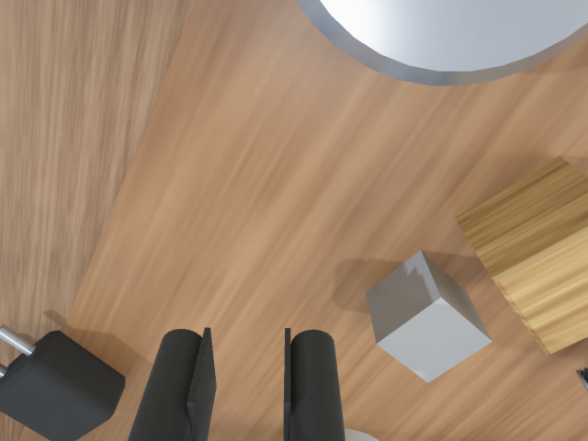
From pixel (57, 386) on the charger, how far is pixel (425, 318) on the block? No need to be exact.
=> Around 14 centimetres.
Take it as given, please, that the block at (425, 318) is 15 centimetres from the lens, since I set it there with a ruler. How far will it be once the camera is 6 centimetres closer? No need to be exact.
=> 9 centimetres.
